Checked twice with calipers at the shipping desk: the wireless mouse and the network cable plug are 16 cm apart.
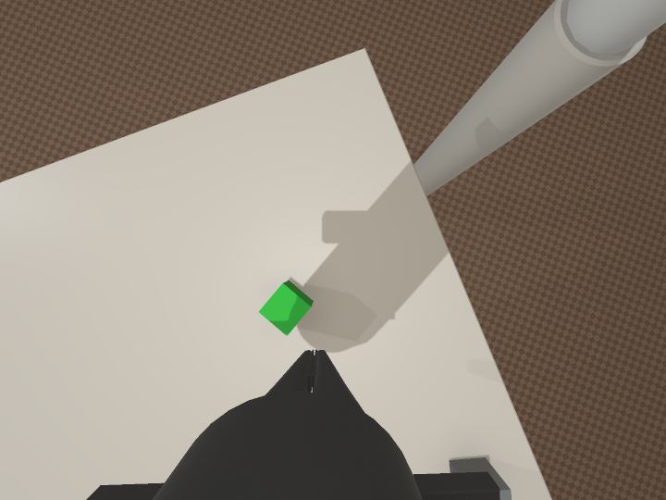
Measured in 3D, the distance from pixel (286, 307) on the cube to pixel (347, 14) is 123 cm.
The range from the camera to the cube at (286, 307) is 20 cm.
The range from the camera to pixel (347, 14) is 96 cm.
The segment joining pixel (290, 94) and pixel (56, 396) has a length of 35 cm.
